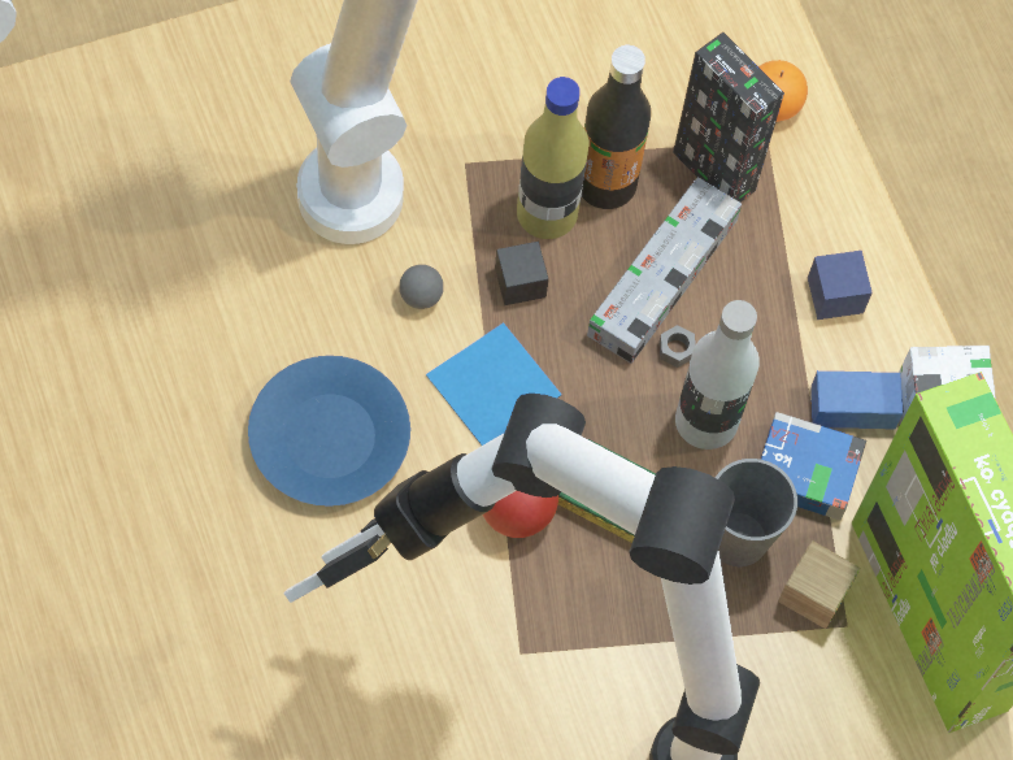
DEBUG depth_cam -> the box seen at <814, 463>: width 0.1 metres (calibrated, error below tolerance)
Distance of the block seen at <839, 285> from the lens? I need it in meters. 2.69 metres
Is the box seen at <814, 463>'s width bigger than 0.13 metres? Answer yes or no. No
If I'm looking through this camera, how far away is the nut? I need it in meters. 2.71 metres
